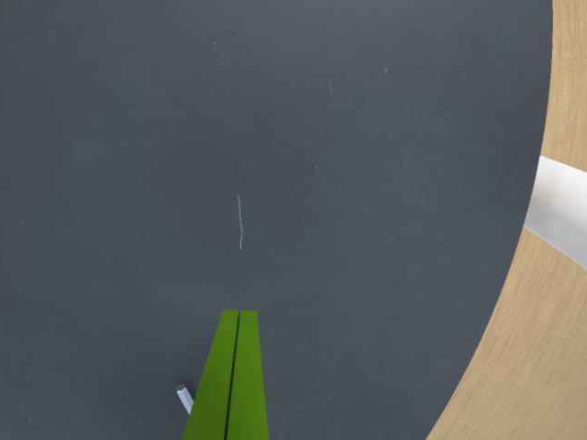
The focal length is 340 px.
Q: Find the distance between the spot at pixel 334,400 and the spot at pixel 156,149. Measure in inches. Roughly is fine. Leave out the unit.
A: 7
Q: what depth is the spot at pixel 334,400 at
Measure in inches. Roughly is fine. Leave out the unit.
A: 8
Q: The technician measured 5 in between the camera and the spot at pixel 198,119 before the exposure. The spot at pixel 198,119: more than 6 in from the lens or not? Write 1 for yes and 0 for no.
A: 0
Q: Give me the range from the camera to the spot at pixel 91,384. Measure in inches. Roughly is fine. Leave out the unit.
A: 7
